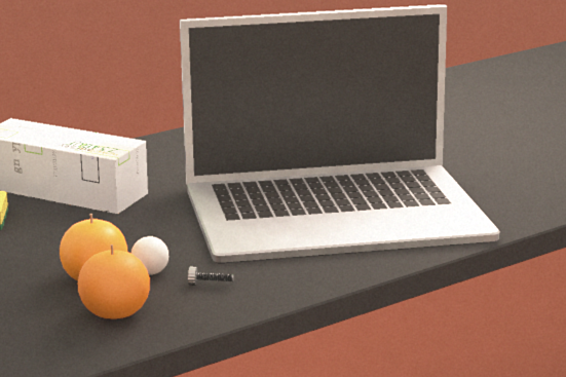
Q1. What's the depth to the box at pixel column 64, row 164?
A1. 1.53 meters

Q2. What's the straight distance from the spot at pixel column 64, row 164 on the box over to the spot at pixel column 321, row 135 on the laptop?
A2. 0.31 meters

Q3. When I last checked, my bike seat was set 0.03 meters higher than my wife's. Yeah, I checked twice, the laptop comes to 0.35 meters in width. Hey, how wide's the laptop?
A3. 0.35 meters

